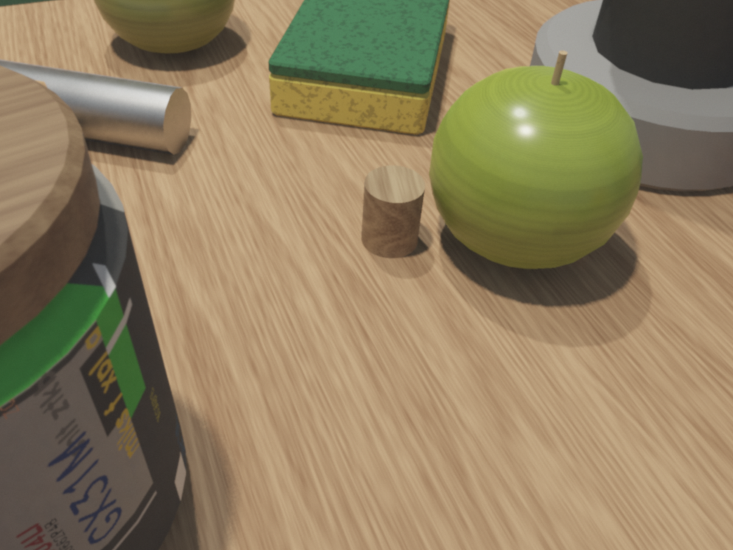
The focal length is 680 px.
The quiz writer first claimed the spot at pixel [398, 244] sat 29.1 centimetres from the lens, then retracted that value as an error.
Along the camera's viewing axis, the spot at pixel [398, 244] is 24 centimetres out.
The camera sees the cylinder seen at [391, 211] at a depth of 22.9 centimetres.
